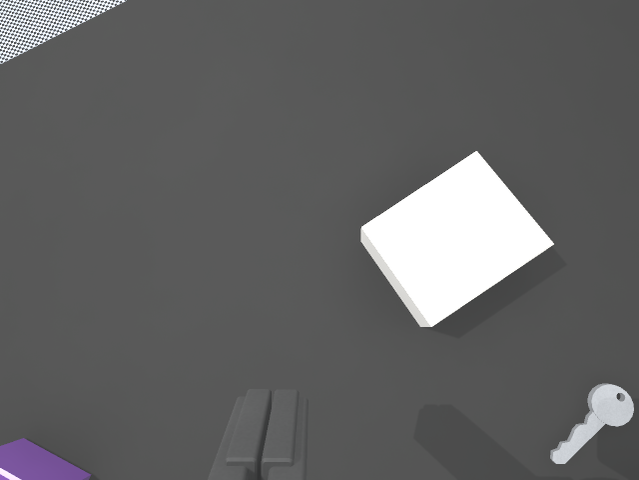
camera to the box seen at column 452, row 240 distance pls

186 mm

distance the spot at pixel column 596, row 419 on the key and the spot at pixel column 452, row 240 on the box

113 mm

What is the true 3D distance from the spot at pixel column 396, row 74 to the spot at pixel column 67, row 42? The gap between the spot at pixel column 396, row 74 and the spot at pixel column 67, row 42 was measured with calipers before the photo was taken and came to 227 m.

About 227 mm, going by the photo. Is 227 m a typo?

